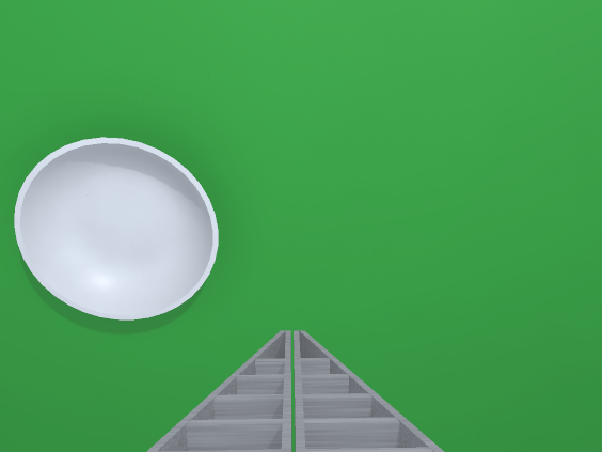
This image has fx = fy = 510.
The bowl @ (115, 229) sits 300 millimetres from the camera.
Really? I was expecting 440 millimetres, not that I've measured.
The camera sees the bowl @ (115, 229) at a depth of 300 millimetres.
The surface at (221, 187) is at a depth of 302 millimetres.
